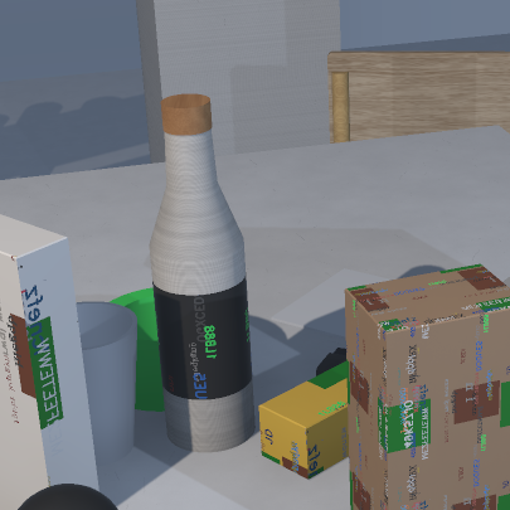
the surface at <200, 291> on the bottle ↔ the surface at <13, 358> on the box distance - 0.132 meters.
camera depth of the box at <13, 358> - 0.747 meters.
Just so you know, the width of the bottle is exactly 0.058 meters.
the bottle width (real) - 0.058 meters.
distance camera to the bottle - 0.834 meters.
